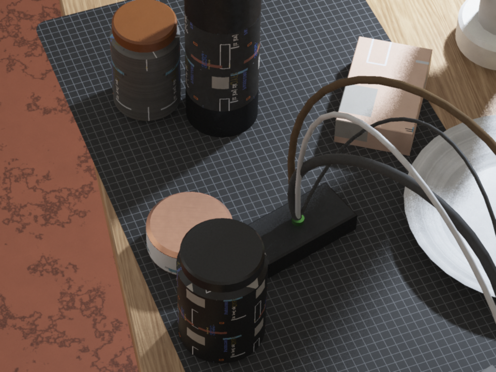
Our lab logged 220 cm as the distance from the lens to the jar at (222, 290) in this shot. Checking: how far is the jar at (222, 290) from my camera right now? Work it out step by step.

Depth = 220.0 cm (from the question)
There's nothing to calculate: the depth is 220.0 cm.
